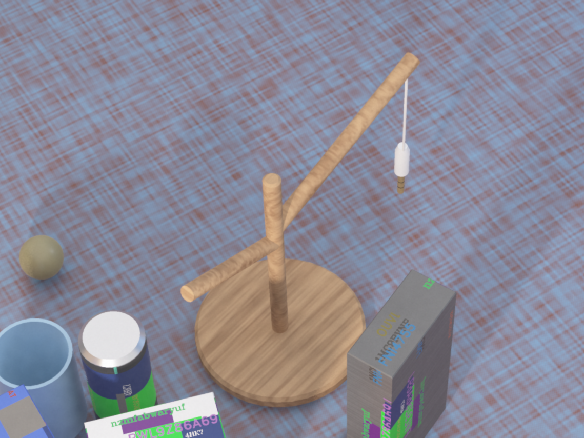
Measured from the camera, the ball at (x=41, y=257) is 4.8 ft away.
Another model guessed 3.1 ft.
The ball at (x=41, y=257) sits 4.8 ft from the camera.
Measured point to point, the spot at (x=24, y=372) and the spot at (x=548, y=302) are 1.5 ft apart.
